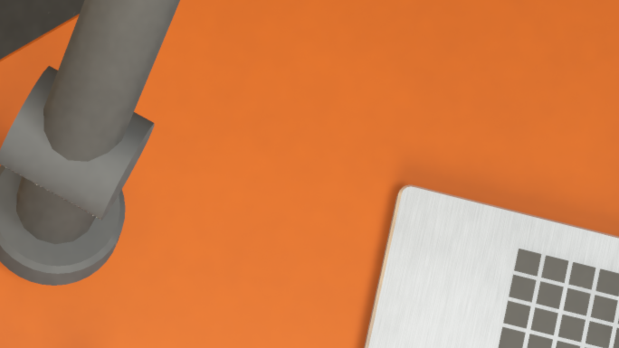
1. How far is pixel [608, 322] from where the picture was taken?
~10ft.
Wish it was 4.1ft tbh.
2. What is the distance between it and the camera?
~10ft.
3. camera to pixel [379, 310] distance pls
~9.9ft.
